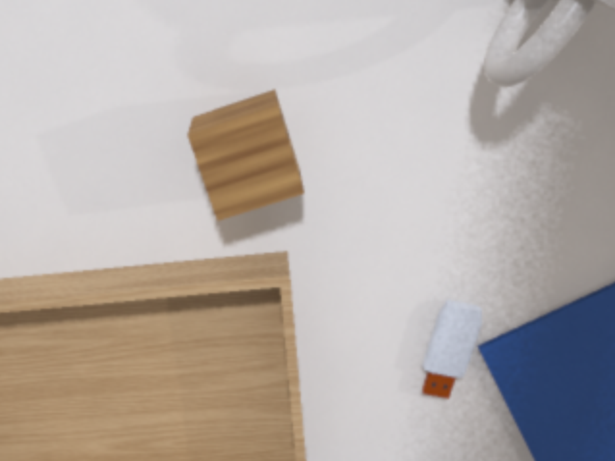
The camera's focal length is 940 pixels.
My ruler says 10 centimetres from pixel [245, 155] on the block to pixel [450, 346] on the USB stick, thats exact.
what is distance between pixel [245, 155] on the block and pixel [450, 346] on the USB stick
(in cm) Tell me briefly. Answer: 10 centimetres
